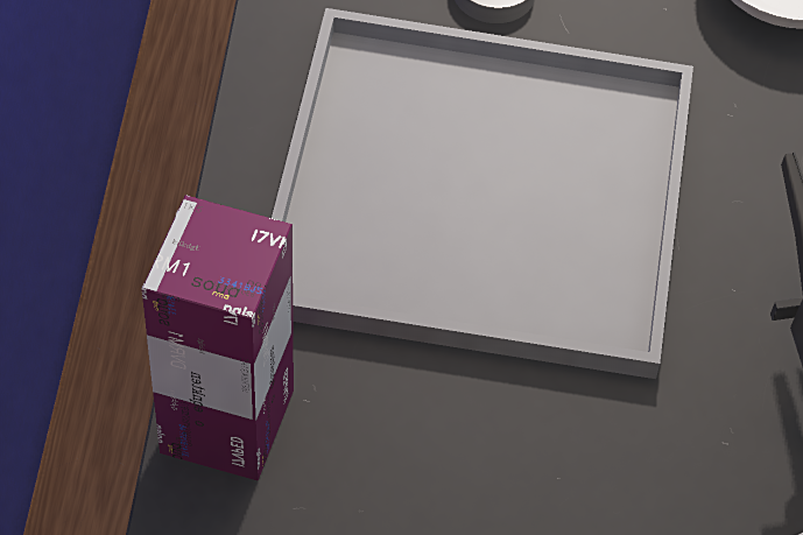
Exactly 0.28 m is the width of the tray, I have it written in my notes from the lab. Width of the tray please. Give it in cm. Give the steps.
Real size ~ 28.0 cm (your figure)
Answer: 28.0 cm
